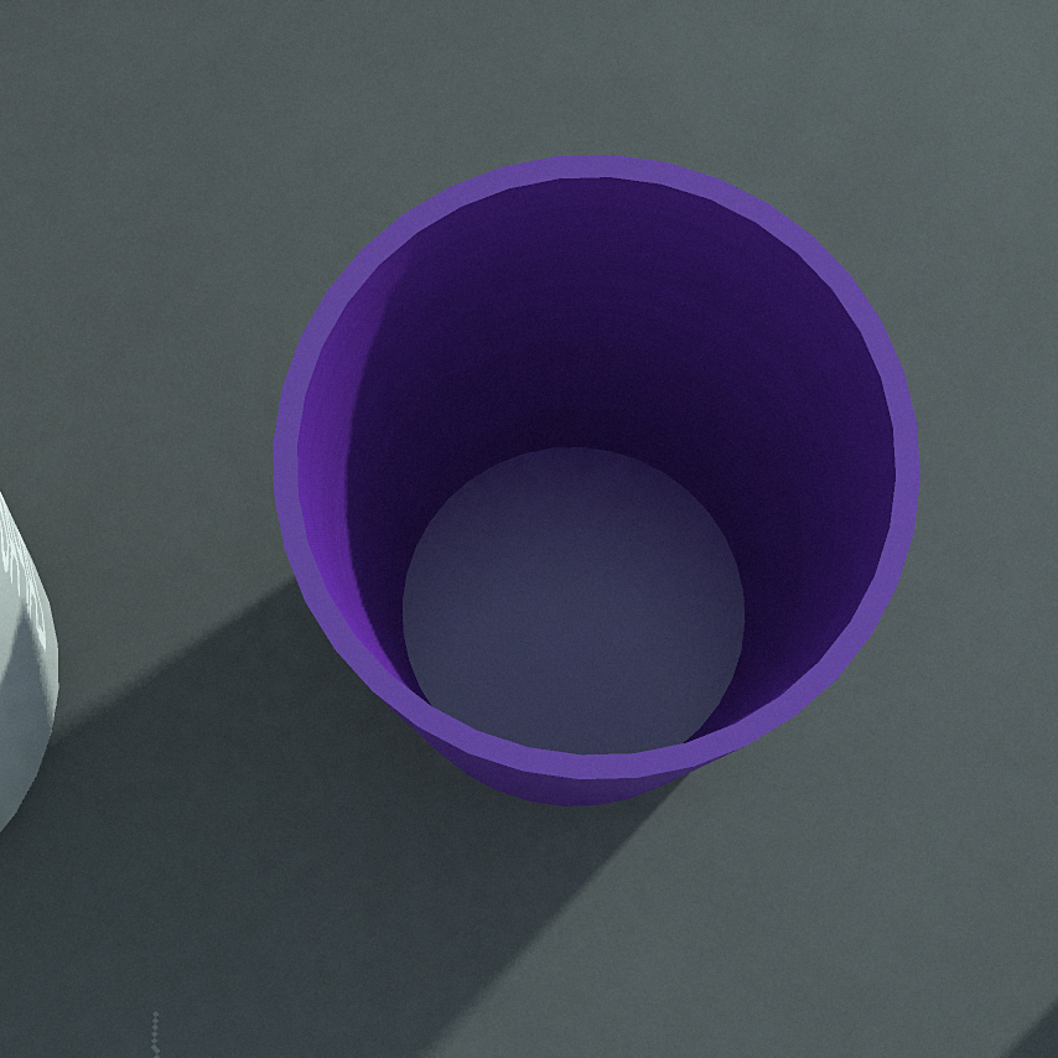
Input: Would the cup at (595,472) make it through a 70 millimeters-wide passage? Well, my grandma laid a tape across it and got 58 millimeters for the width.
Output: Yep.
